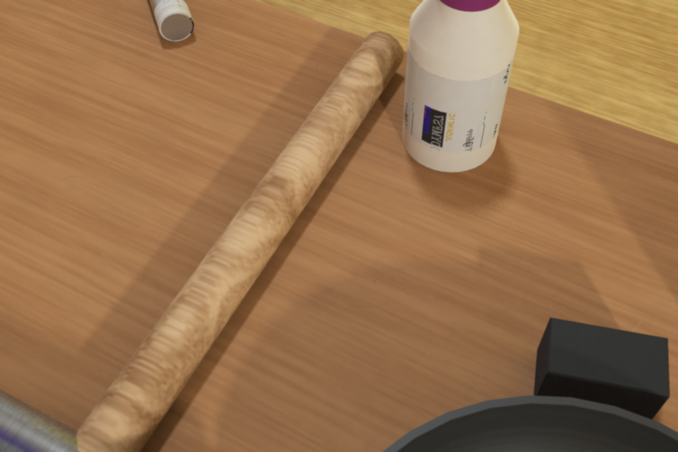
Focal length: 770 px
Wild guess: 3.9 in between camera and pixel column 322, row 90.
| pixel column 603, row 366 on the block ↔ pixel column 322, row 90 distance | 8.8 in |
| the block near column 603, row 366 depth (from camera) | 11.9 in |
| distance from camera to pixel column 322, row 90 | 17.3 in |
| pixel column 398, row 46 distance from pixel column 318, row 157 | 3.7 in |
